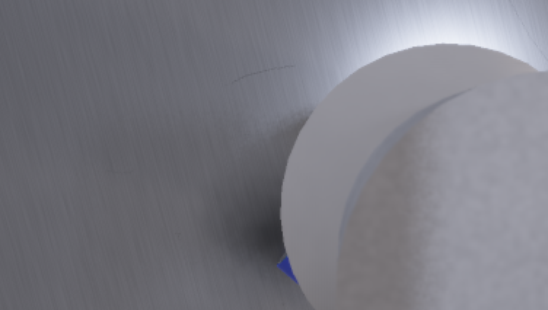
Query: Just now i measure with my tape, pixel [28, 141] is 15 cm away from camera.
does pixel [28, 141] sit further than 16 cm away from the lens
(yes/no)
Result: no
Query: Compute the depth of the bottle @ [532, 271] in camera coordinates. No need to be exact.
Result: 3 cm
